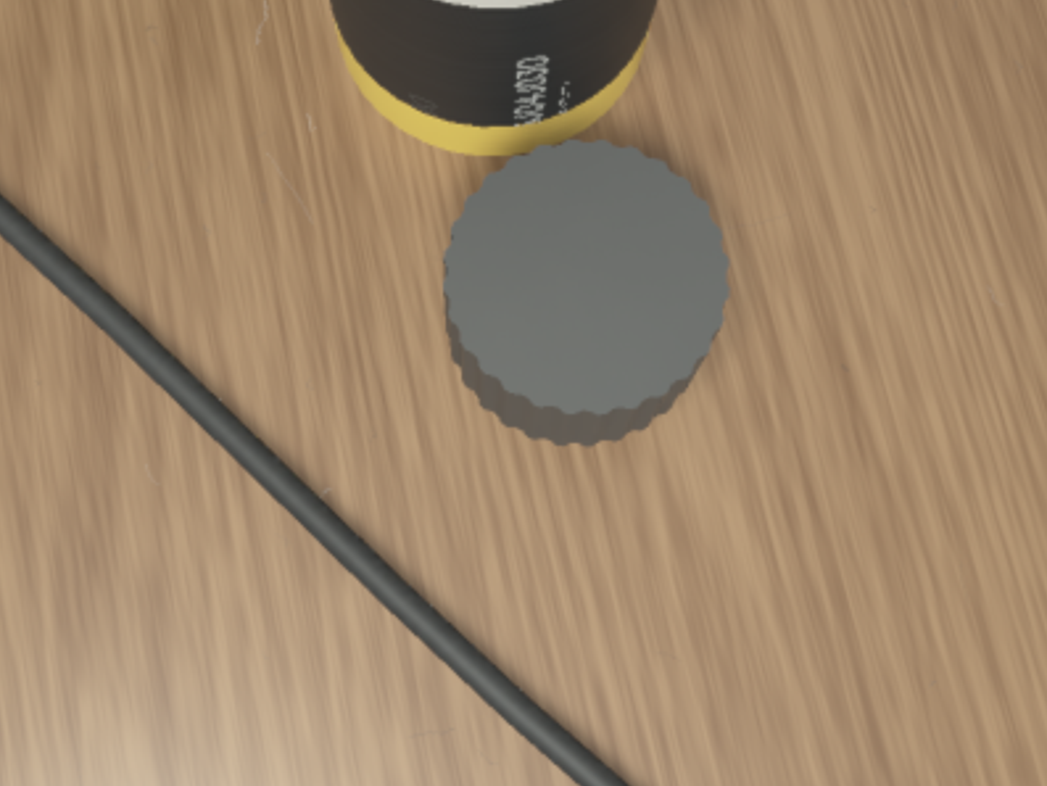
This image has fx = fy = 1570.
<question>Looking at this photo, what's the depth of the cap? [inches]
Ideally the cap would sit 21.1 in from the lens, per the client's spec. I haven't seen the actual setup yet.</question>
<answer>10.6 in</answer>
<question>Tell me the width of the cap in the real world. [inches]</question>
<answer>1.9 in</answer>
